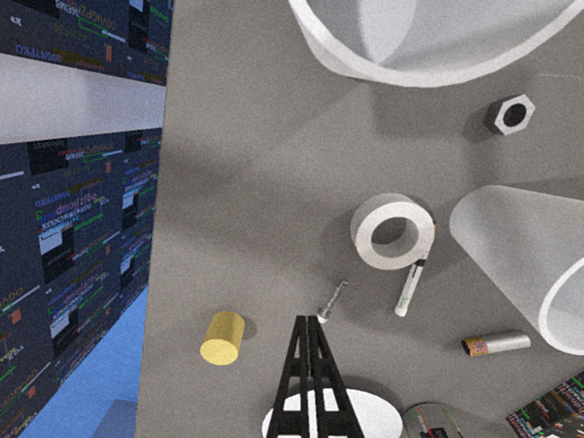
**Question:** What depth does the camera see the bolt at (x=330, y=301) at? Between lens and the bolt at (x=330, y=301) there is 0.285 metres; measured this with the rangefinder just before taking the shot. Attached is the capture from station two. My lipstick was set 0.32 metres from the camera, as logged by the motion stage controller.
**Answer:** 0.285 metres.

